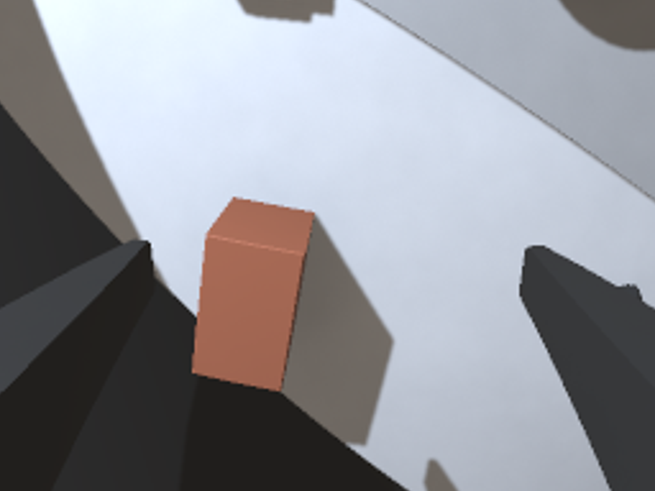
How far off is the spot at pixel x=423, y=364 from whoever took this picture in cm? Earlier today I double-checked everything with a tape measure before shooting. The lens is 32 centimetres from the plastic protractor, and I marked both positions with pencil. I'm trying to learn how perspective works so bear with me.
31.2 centimetres

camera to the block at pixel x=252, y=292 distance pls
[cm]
23.7 centimetres

